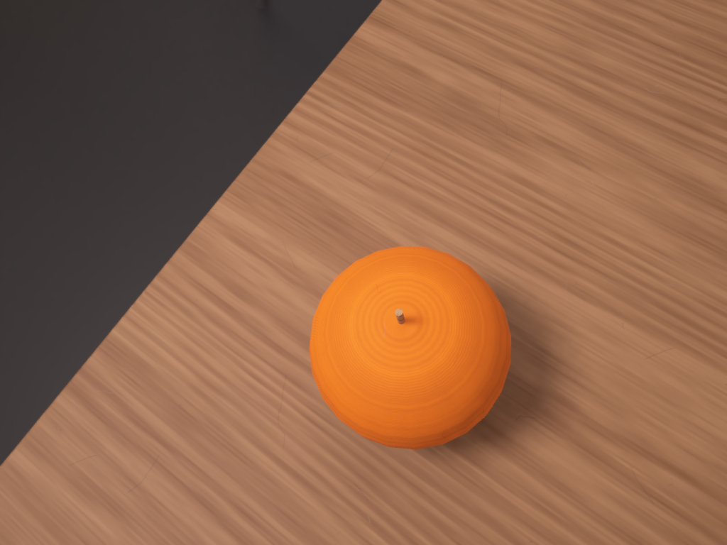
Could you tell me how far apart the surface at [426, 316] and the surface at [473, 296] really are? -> 2 centimeters.
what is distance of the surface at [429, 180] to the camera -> 30.9 centimeters.
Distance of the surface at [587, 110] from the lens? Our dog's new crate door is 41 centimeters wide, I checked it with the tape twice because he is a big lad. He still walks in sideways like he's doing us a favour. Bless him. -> 31 centimeters.
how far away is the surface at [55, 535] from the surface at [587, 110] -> 31.5 centimeters.
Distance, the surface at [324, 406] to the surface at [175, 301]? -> 9.1 centimeters.
